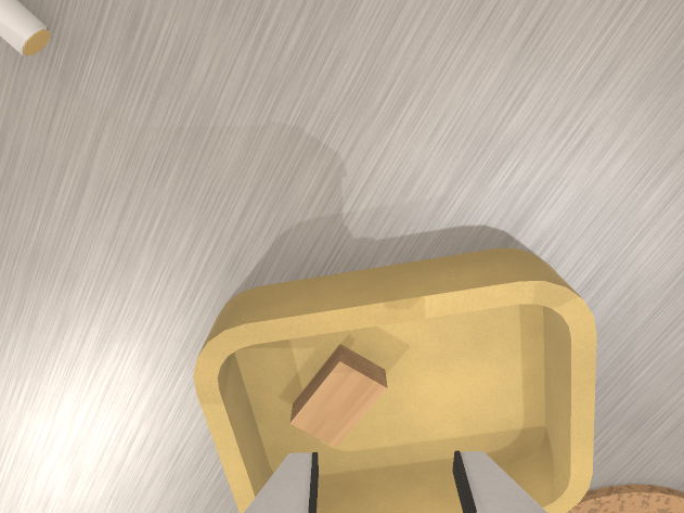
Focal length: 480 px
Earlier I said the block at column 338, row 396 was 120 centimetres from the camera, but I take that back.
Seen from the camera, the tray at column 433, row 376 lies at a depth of 18 centimetres.
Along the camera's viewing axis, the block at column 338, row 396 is 17 centimetres out.
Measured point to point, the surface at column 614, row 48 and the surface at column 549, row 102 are 2.2 centimetres apart.
